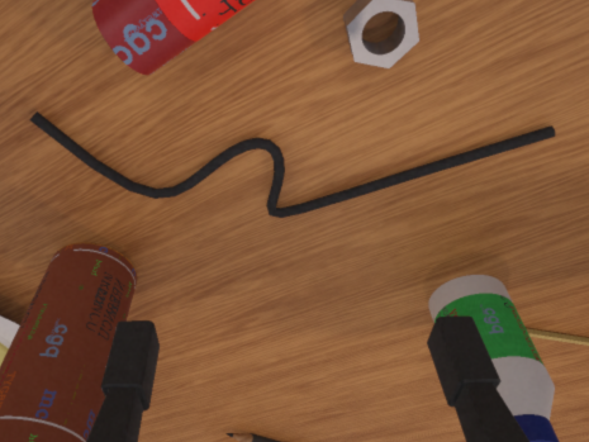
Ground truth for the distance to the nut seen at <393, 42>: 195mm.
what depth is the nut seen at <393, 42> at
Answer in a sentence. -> The nut seen at <393, 42> sits 195mm from the camera.
